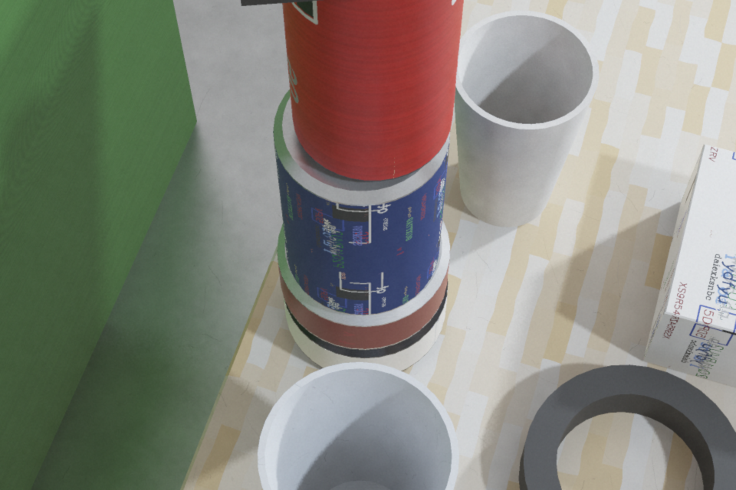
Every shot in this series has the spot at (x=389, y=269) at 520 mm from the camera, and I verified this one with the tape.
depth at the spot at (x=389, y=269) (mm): 520
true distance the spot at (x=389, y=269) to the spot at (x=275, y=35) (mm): 1027
